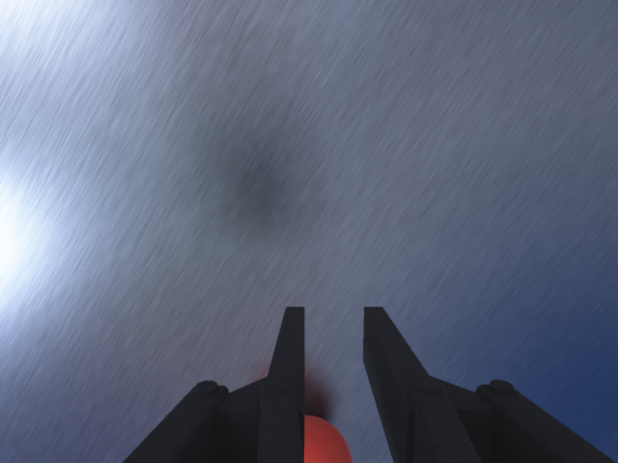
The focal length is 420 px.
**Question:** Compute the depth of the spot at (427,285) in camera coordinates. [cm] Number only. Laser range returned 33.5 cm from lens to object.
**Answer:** 33.5

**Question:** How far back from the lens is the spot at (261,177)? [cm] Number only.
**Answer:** 29.3

